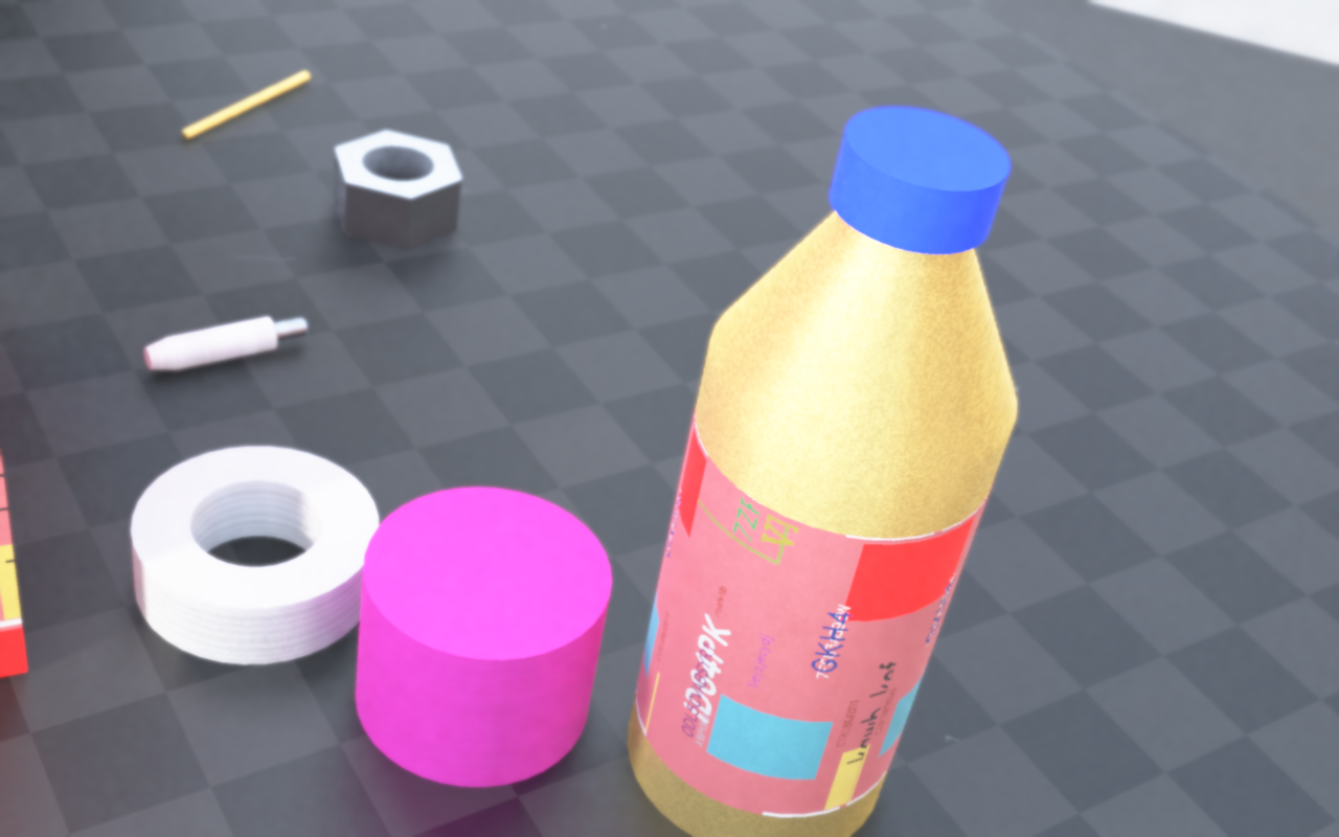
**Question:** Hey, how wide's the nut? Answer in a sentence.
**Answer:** The span of the nut from edge to edge is 1.6 inches.

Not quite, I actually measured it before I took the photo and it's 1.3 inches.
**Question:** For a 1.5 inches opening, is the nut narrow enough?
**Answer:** Yes.

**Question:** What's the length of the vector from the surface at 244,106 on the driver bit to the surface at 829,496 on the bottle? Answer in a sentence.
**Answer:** The segment joining the surface at 244,106 on the driver bit and the surface at 829,496 on the bottle has a length of 11.6 inches.

